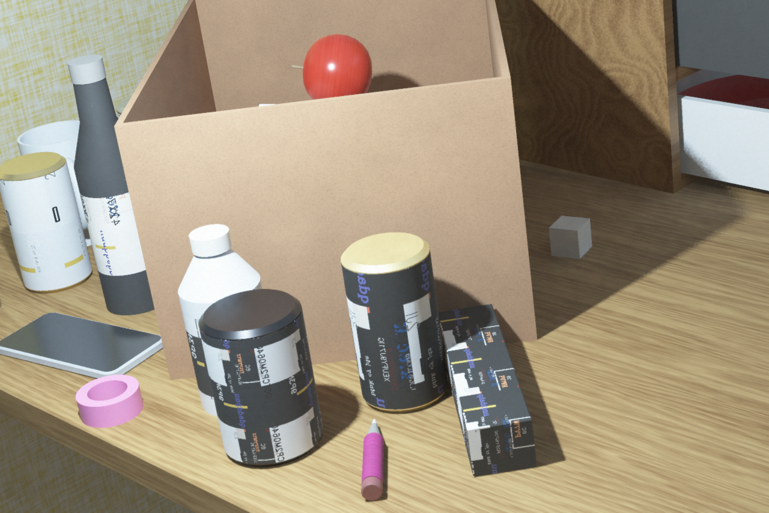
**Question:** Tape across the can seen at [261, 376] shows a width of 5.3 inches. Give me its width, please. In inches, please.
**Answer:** 5.3 inches

